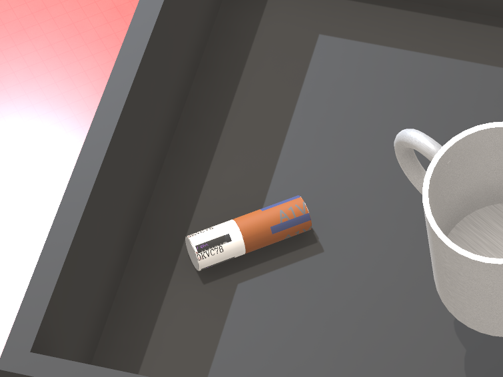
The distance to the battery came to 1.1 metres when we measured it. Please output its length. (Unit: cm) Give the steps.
Distance ≈ 110.0 cm (your figure)
Endpoints: (189, 254), (307, 211)
Span in the image = √((307 − 189)² + (254 − 211)²) = 126 px
Focal length ≈ 2450 px
Actual span = distance × span in the image / focal length = 110.0 × 126 / 2450 = 5.7 cm
